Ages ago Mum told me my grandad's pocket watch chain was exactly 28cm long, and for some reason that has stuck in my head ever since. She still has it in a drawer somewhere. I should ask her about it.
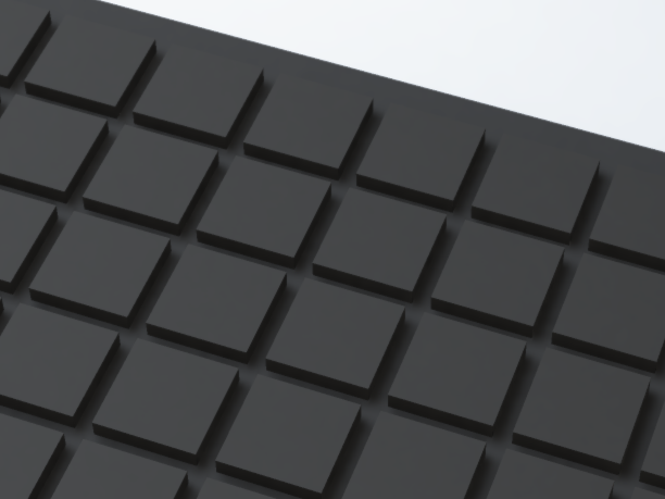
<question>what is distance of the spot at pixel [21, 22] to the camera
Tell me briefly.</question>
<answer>36.7cm or so.</answer>
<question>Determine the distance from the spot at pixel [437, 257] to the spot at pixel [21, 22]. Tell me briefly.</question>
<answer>roughly 8.3cm</answer>
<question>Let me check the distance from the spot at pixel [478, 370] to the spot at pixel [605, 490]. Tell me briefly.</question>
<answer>Looks like 2.7cm.</answer>
